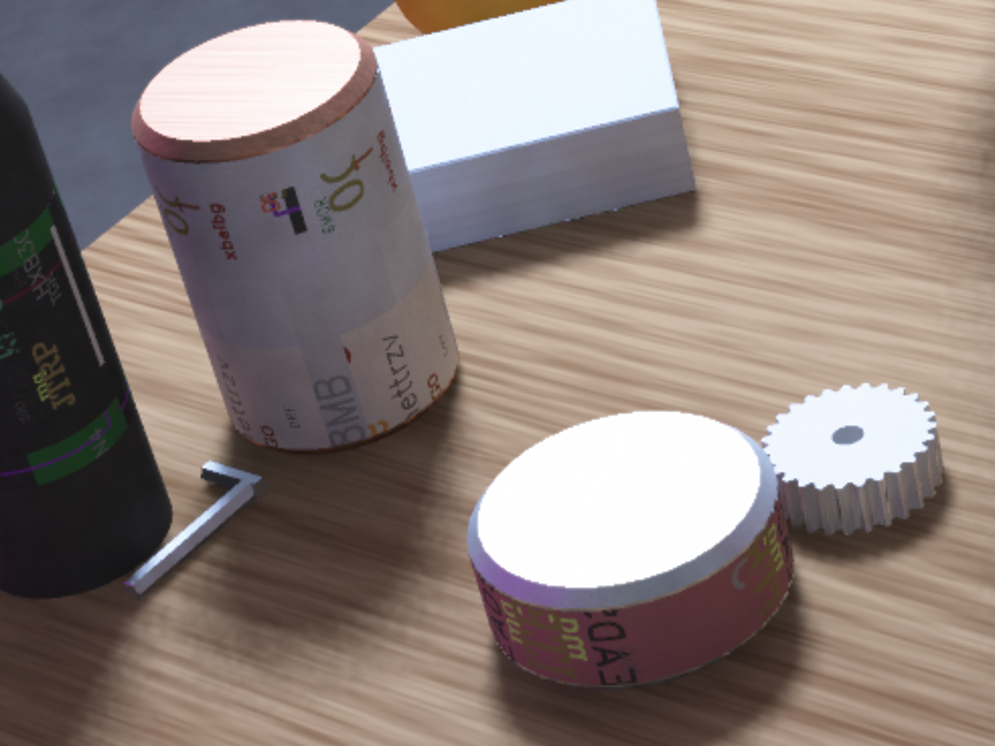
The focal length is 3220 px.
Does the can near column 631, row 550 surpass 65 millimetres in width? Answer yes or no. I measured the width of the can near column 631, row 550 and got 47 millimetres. no
